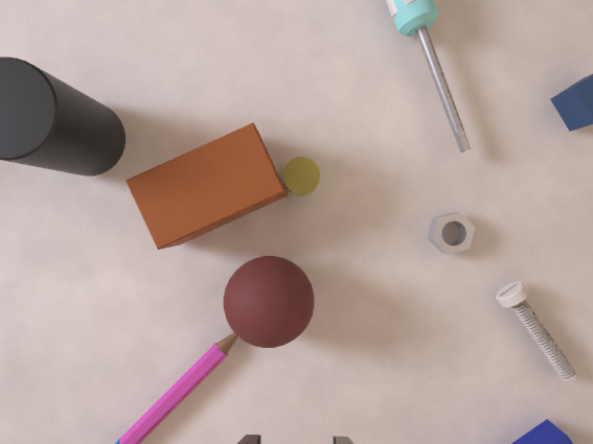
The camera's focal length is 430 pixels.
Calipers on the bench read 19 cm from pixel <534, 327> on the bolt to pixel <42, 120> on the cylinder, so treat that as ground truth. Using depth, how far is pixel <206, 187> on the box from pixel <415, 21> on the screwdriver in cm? 10.1 cm.
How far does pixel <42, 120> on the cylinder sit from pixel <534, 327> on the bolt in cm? 19 cm.
